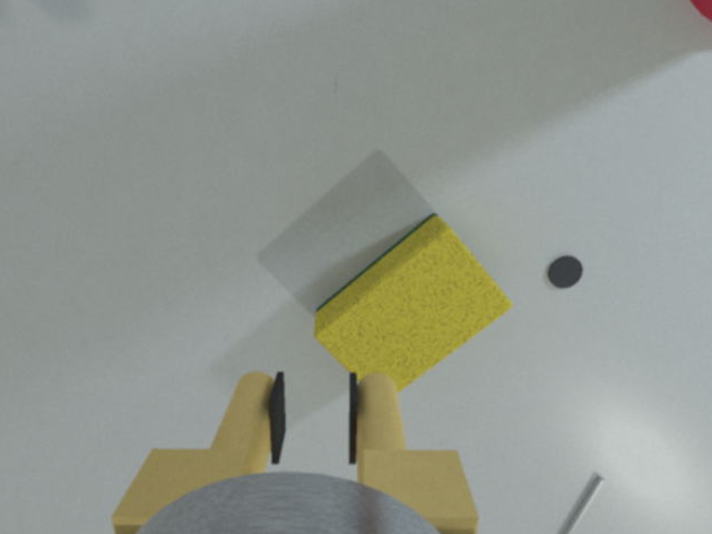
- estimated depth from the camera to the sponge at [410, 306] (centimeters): 25
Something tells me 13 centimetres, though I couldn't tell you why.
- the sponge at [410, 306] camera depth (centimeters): 25
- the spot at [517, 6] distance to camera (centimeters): 24
